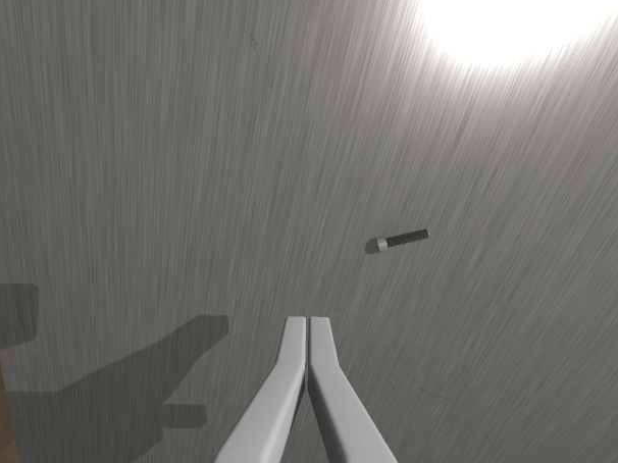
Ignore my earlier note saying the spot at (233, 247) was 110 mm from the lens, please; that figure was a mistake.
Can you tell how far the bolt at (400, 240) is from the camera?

About 184 mm

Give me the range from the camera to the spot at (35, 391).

About 237 mm

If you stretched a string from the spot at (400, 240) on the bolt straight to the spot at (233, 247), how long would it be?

About 101 mm

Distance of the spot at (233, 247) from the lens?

About 193 mm

